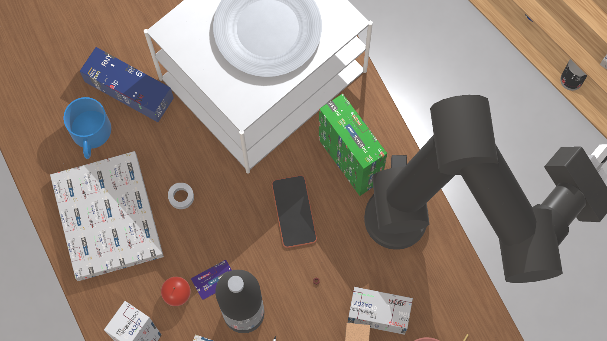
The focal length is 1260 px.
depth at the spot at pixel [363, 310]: 8.6 feet
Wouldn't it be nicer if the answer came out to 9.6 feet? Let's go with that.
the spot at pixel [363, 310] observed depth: 8.6 feet
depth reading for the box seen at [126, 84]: 9.1 feet
